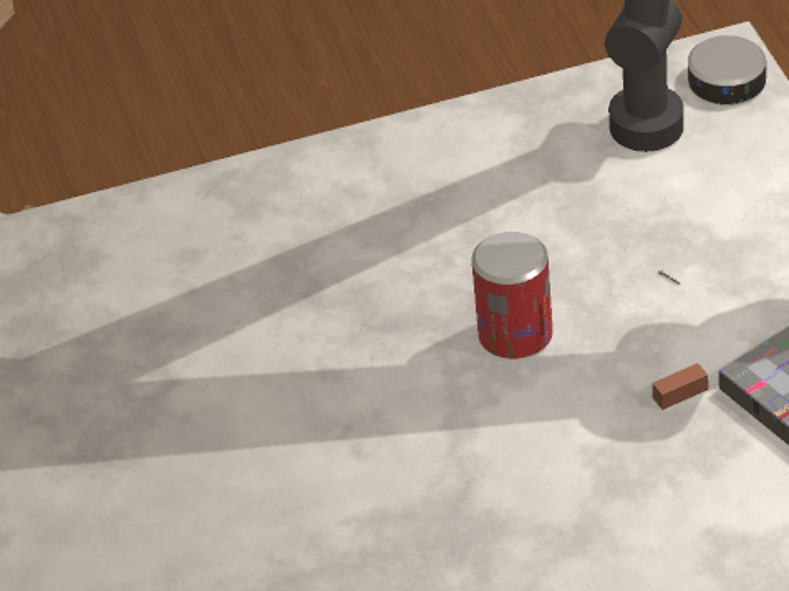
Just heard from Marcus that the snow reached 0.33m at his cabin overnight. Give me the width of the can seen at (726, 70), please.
0.08m
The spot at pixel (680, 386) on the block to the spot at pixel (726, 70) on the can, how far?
0.46m
